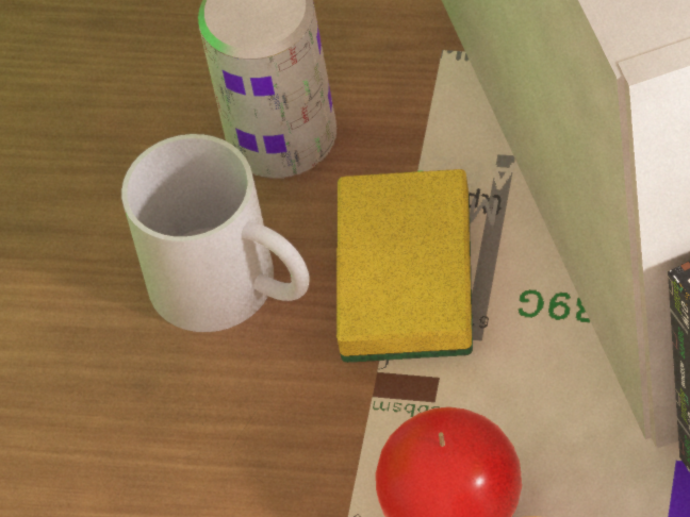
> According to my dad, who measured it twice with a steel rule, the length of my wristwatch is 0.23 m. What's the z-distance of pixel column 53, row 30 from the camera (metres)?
2.09 m.
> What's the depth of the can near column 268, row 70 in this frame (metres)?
1.92 m.
